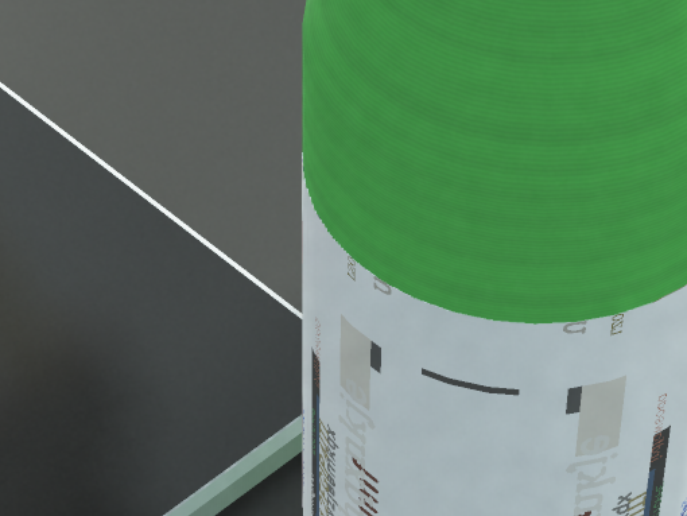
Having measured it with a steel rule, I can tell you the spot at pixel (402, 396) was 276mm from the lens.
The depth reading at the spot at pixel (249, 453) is 353mm.
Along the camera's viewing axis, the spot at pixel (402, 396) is 276mm out.
